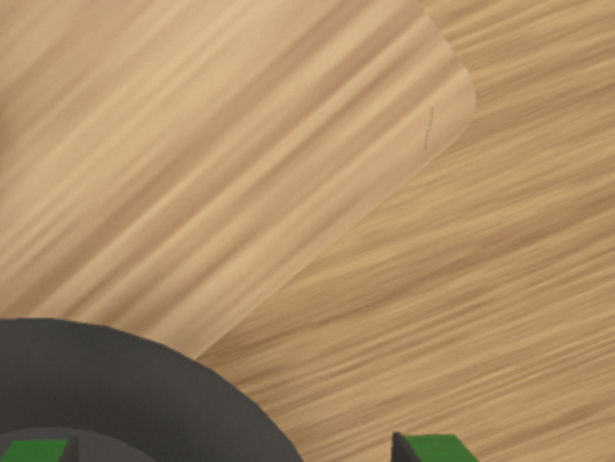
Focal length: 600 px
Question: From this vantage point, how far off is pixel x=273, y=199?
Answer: approximately 16.6 centimetres

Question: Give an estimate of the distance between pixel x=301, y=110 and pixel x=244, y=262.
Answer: approximately 4.3 centimetres

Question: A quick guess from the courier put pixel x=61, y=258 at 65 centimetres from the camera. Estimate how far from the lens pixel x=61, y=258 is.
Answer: approximately 15.8 centimetres

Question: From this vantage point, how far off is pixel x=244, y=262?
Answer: approximately 16.7 centimetres

